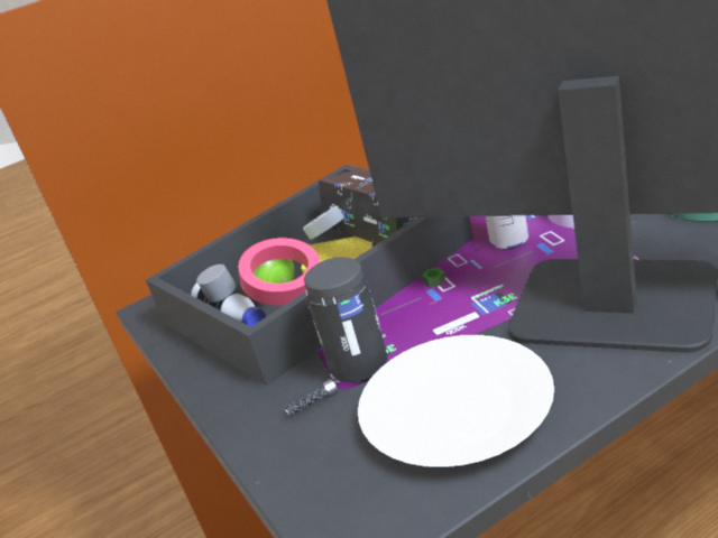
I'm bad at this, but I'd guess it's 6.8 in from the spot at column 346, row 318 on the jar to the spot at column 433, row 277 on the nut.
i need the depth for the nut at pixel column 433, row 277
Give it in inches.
42.3 in
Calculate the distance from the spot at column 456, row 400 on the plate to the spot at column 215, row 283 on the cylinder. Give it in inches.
14.8 in
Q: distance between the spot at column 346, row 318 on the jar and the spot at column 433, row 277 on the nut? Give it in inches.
8.6 in
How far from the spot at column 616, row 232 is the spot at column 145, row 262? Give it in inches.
33.9 in
